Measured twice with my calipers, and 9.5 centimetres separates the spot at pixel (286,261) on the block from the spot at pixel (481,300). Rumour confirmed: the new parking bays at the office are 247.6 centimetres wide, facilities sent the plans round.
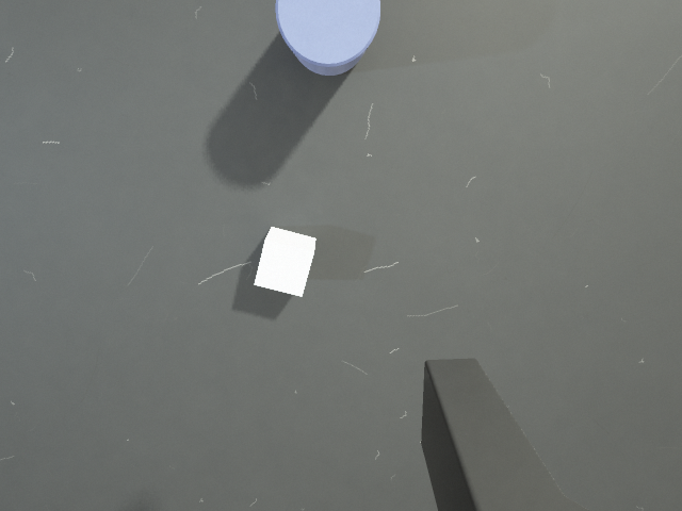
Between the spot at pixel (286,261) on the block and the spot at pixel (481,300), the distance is 9.5 centimetres.
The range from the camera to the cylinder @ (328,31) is 14 centimetres.
